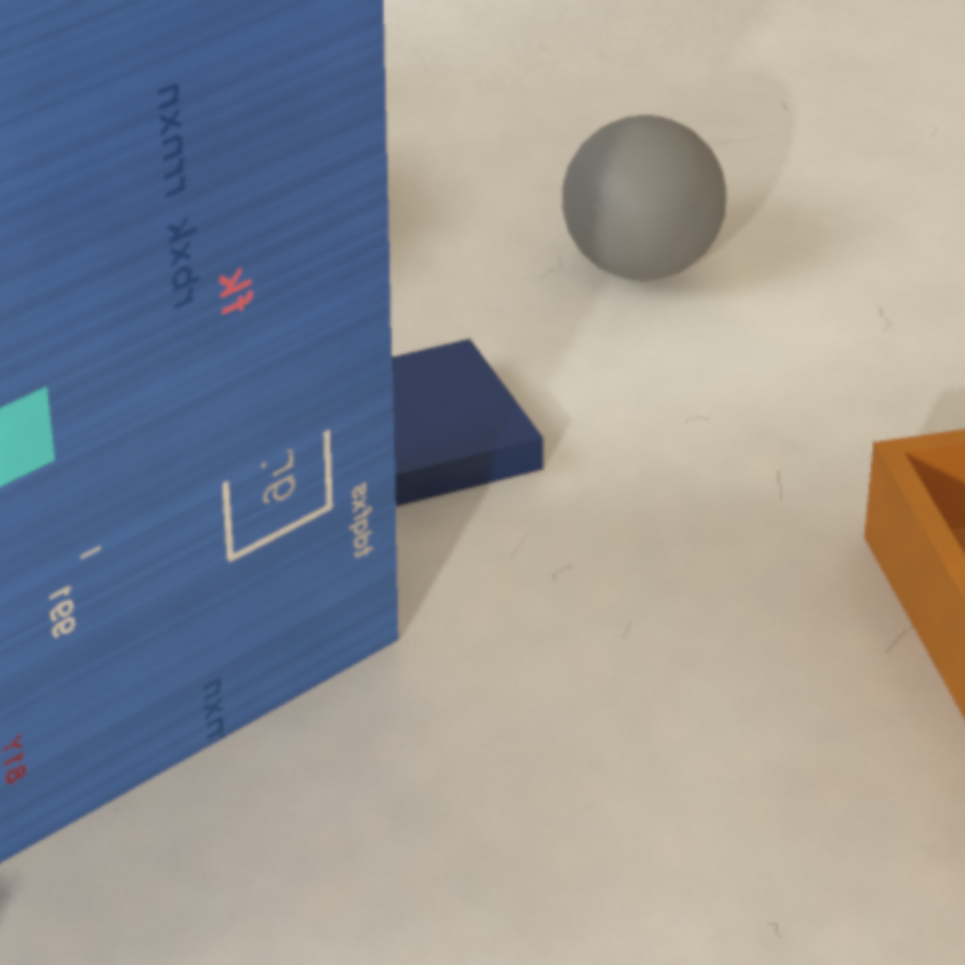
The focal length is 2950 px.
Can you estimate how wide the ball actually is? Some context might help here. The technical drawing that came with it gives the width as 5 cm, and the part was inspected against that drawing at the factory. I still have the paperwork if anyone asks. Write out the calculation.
Real size ~ 5.0 cm (given)
Answer: 5.0 cm
